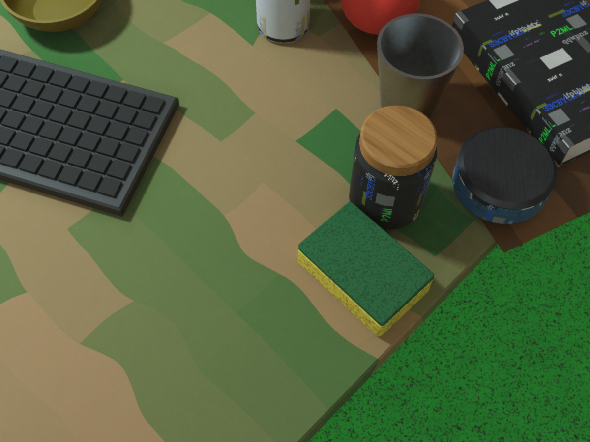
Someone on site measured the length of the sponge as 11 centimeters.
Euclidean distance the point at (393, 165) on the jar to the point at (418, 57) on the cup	20 centimeters
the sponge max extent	11 centimeters
